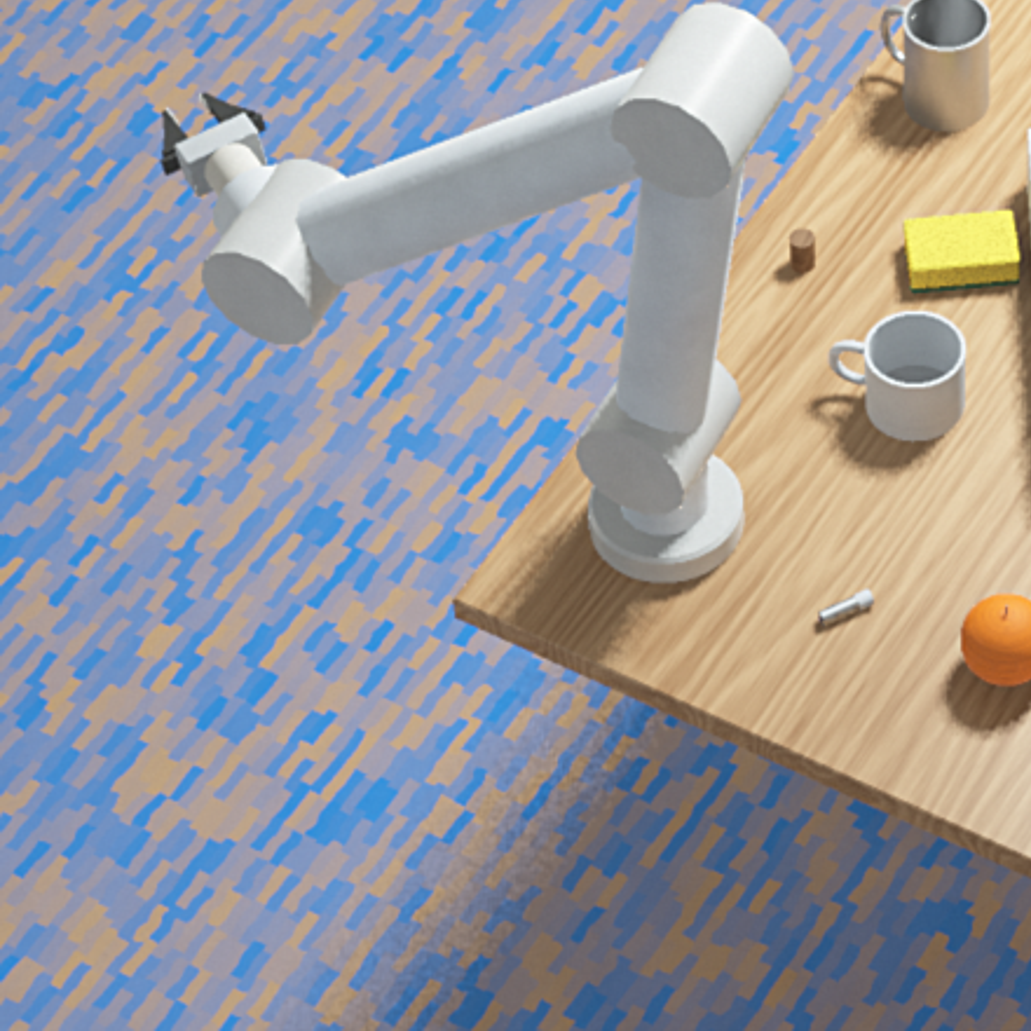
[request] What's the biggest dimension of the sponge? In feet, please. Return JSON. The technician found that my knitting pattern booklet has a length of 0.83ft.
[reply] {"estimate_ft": 0.3}
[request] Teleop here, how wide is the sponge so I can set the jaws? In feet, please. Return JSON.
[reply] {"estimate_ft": 0.2}
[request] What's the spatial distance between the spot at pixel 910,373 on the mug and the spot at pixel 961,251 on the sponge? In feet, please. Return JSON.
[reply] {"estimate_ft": 0.5}
